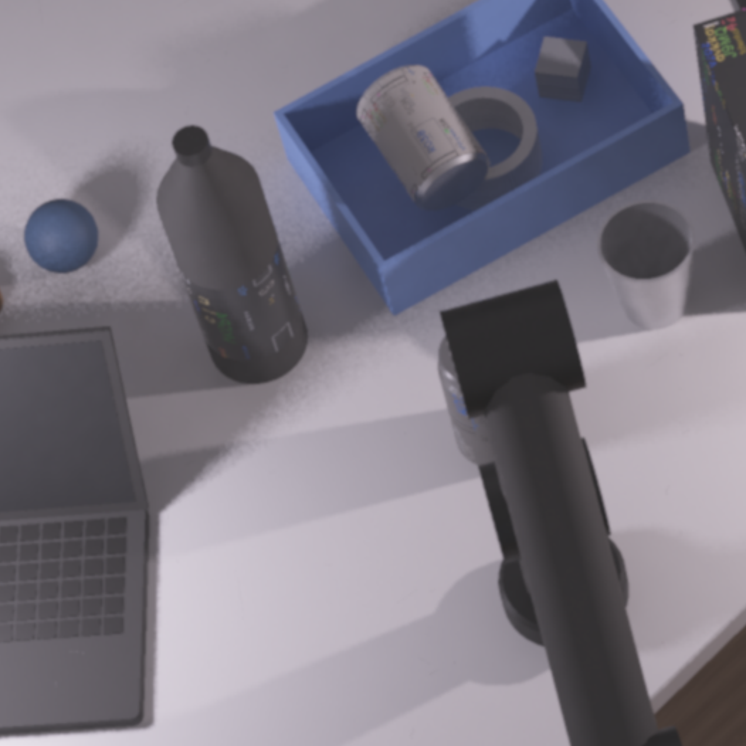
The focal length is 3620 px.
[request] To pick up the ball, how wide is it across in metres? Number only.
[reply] 0.07
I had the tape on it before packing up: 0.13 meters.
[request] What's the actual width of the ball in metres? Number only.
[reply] 0.13
